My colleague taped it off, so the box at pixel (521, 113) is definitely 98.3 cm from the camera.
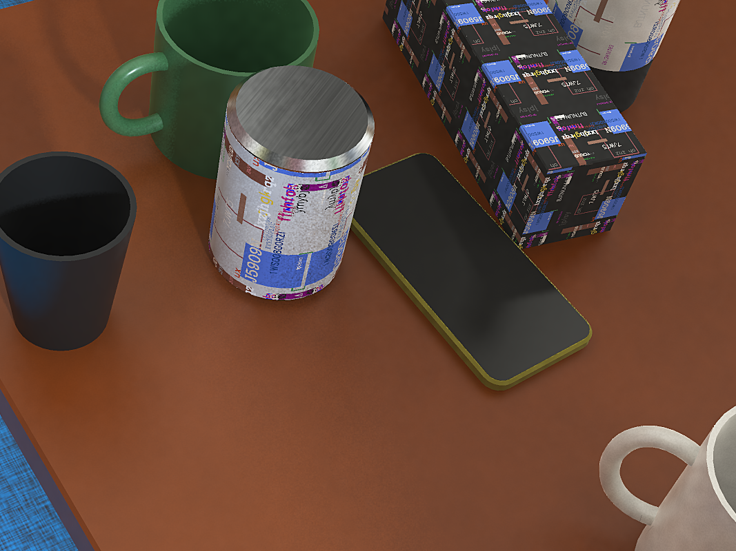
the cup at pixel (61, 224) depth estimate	89.1 cm
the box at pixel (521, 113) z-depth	98.3 cm
